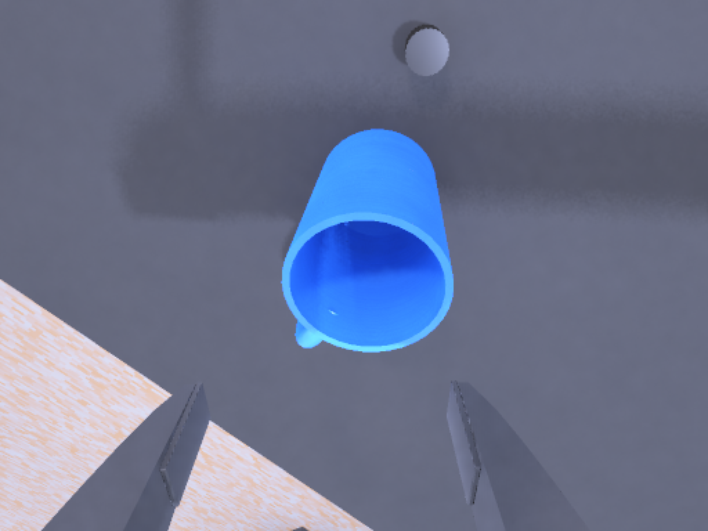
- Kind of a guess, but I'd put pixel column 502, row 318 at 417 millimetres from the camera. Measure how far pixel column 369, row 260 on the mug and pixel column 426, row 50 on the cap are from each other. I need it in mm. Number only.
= 106
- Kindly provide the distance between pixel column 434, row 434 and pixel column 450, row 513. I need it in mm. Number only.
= 127
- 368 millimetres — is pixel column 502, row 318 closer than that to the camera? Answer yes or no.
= Yes
